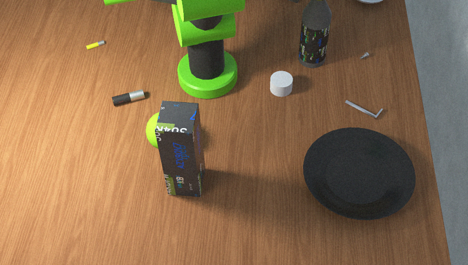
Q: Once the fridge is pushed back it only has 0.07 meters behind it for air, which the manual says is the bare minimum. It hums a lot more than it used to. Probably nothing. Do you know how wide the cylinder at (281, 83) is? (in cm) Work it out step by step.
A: Depth: about 126.9 cm
Endpoints: (270, 82), (292, 84)
Size in the image = sqrt((292 - 270)^2 + (84 - 82)^2) = 22 px
Focal length: about 580 px
True size = depth * size in the image / focal length = 126.9 * 22 / 580 = 4.8 cm
